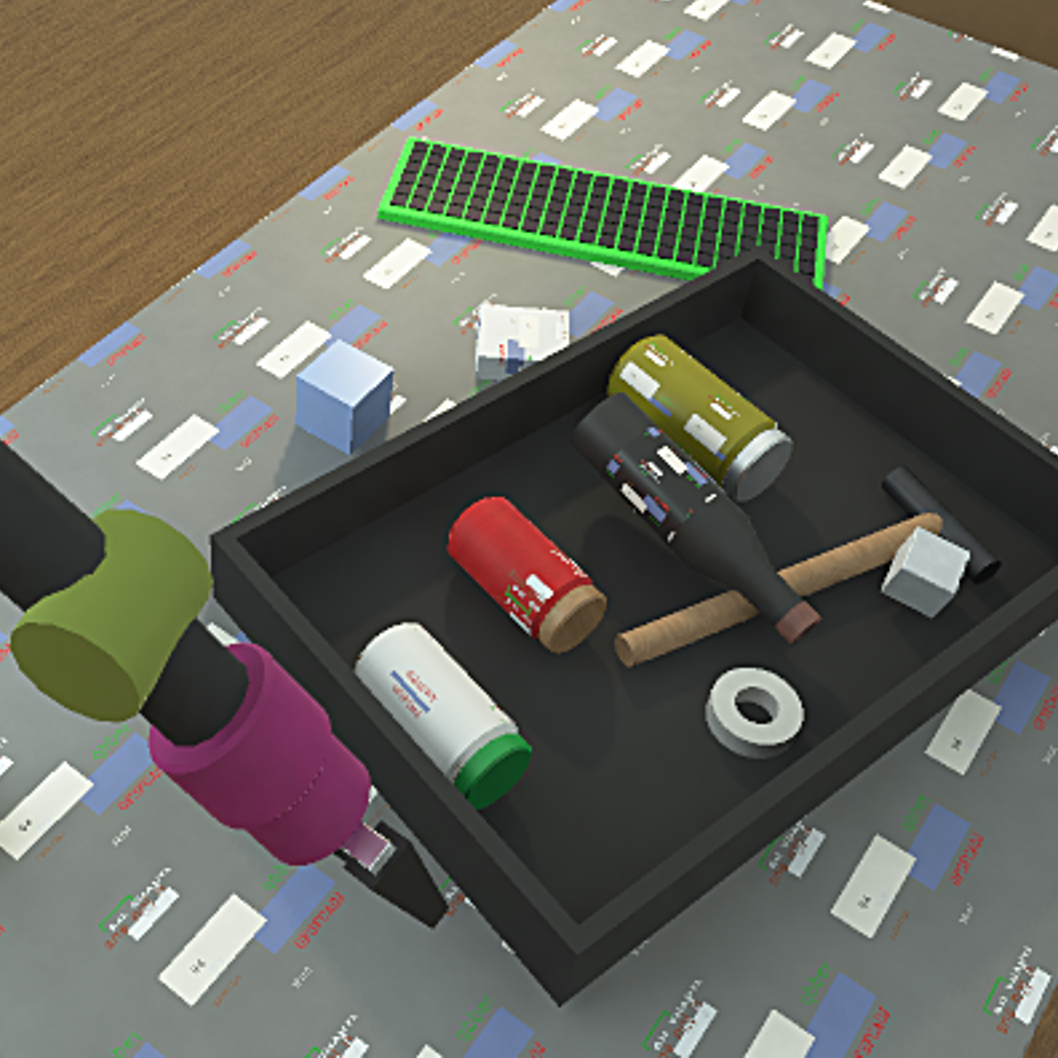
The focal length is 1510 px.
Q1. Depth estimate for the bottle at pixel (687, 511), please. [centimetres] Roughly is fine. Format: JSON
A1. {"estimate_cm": 116}

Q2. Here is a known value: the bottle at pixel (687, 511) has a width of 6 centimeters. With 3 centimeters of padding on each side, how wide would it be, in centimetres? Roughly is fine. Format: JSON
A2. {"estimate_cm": 12}

